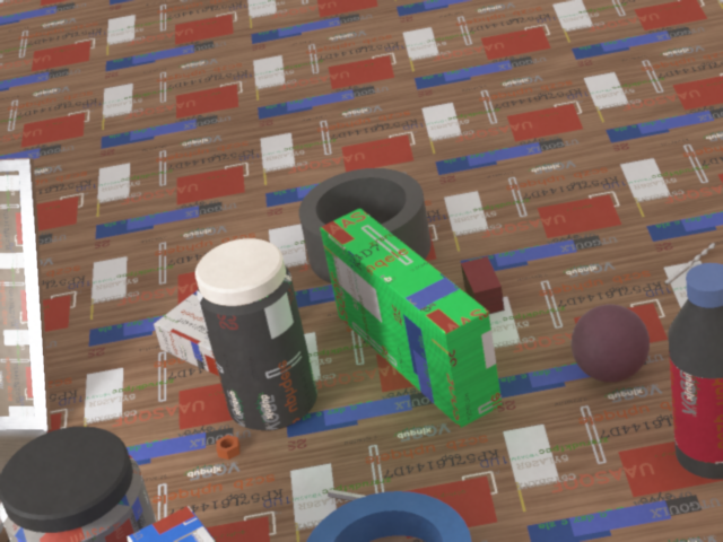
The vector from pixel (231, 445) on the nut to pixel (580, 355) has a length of 26.4 cm.
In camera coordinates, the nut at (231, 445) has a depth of 122.5 cm.
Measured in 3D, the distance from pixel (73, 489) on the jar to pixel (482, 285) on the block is 42.4 cm.
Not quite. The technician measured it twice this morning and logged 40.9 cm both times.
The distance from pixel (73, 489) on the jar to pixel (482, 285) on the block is 40.9 cm.
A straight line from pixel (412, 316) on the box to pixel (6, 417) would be 31.4 cm long.
